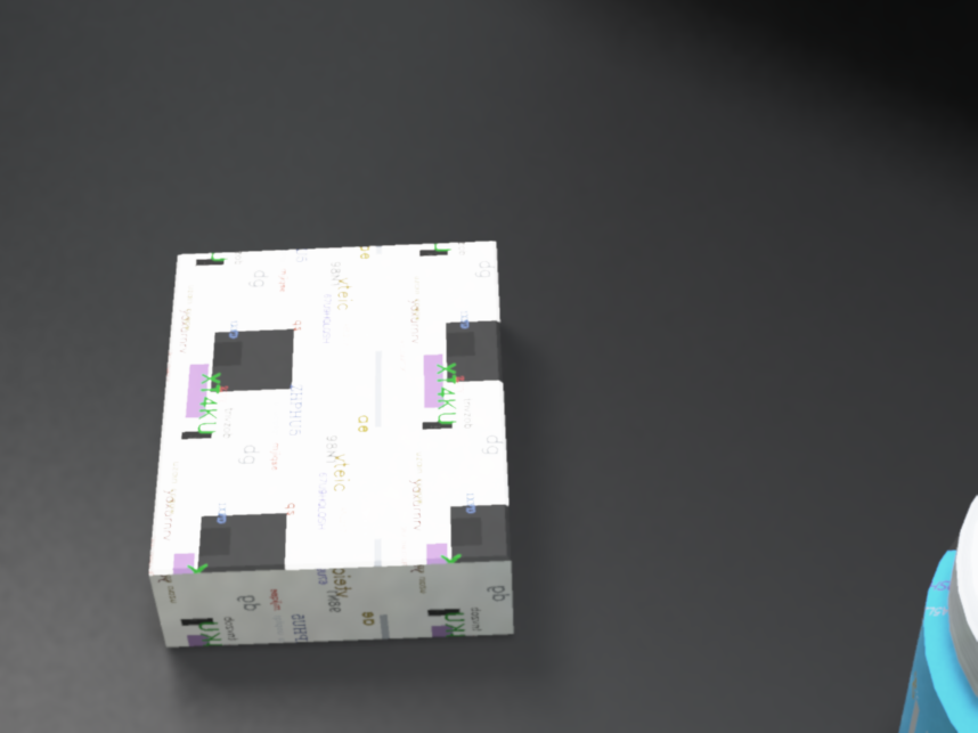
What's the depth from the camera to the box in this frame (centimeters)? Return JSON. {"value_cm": 45.8}
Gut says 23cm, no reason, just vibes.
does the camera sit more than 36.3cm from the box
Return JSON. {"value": true}
